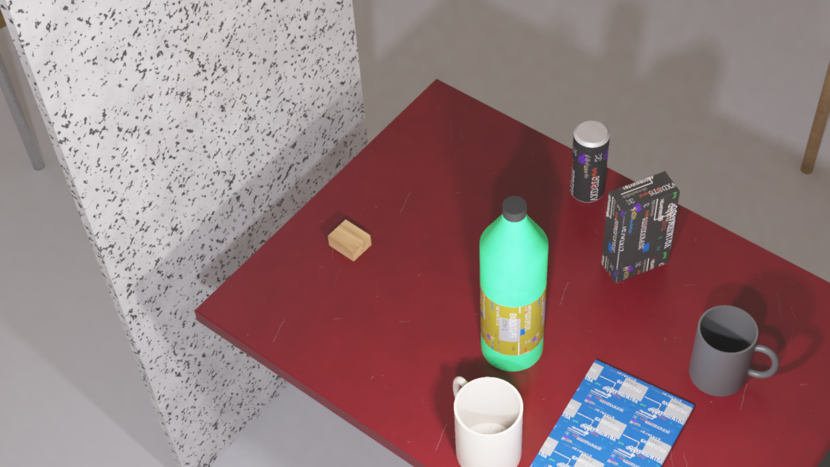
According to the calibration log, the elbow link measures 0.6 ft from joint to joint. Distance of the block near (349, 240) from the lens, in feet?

6.6

